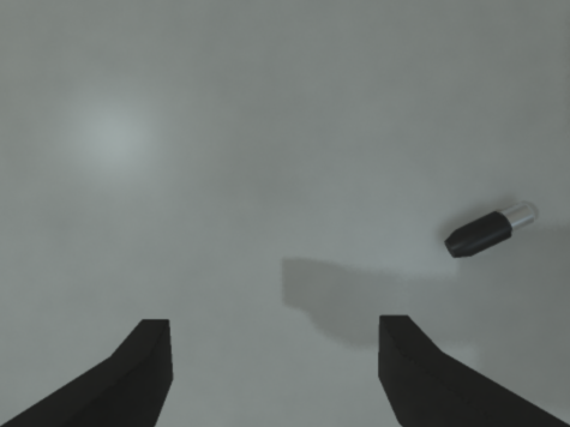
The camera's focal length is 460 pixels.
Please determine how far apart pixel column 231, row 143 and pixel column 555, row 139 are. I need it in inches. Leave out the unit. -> 6.1
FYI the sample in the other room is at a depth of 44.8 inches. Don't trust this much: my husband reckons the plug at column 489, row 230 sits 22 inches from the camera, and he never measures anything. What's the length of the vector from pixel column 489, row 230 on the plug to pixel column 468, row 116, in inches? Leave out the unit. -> 2.2
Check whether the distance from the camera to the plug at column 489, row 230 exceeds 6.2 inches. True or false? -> true
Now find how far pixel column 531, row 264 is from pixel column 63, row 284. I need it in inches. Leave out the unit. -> 9.4
